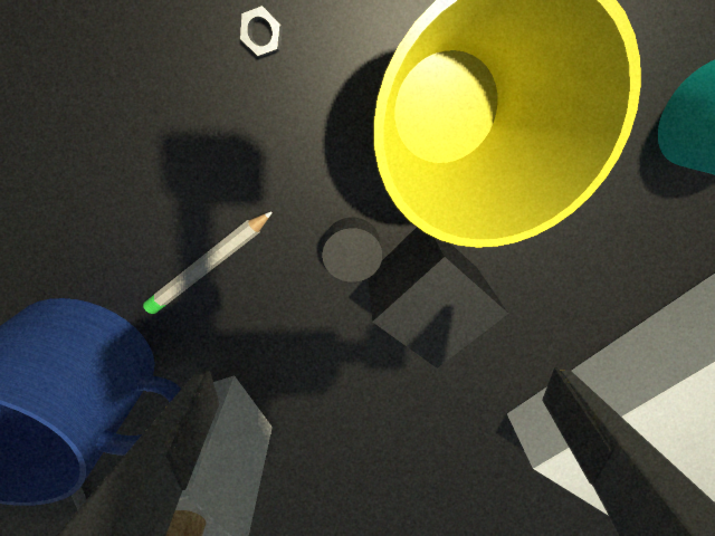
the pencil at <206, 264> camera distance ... 20.5 centimetres
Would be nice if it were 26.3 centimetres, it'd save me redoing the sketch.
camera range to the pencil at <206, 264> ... 20.5 centimetres
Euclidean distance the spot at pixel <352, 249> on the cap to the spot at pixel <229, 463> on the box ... 15.7 centimetres
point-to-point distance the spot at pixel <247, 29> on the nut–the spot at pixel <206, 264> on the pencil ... 12.1 centimetres
